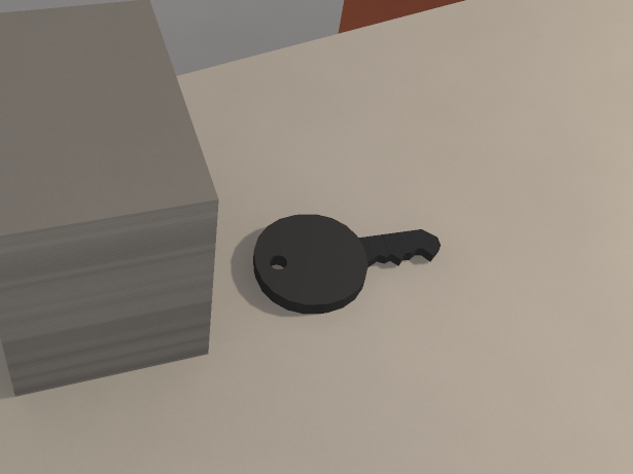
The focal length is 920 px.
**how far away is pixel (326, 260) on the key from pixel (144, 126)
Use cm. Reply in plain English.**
The vector from pixel (326, 260) on the key to pixel (144, 126) has a length of 6.1 cm.

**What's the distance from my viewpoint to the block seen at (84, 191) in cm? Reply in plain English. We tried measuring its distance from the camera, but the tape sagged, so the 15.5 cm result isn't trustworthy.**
Relative to the camera, the block seen at (84, 191) sits at a depth of 15.4 cm.

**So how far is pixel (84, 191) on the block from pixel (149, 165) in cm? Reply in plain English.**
The vector from pixel (84, 191) on the block to pixel (149, 165) has a length of 1.2 cm.

